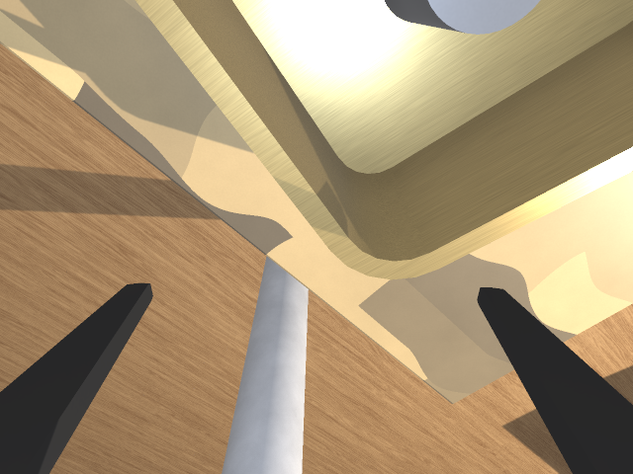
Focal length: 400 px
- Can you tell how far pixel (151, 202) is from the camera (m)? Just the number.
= 1.056
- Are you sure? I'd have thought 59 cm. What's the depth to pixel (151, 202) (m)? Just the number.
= 1.056
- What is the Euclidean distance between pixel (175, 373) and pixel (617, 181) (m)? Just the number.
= 1.417
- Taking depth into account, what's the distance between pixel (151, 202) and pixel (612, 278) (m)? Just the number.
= 1.023
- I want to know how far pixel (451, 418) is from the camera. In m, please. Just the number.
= 1.486
